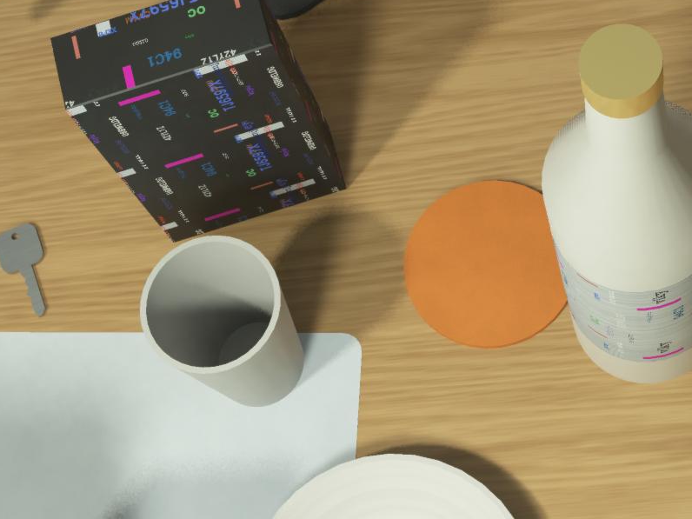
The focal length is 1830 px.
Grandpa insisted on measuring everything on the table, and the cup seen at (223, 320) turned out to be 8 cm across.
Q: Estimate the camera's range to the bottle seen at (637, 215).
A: Around 87.3 cm
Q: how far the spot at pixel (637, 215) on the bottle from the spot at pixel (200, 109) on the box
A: Around 27.9 cm
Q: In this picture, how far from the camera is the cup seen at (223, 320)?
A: Around 113.4 cm
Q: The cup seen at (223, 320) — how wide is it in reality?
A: 8 cm
